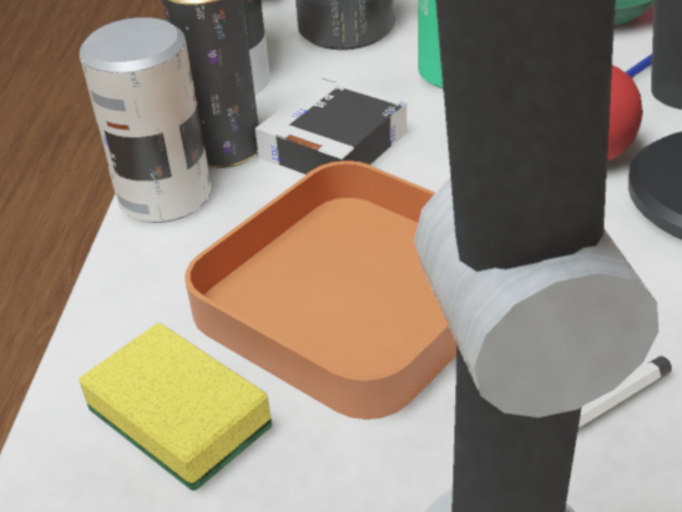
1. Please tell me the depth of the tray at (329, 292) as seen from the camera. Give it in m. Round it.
about 0.61 meters
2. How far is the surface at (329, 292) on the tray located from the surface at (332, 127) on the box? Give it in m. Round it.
about 0.15 meters
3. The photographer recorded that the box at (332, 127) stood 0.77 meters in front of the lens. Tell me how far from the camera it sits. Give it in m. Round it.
0.77 meters
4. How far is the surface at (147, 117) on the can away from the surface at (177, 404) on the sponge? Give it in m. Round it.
about 0.22 meters
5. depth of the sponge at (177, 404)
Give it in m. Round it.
about 0.56 meters
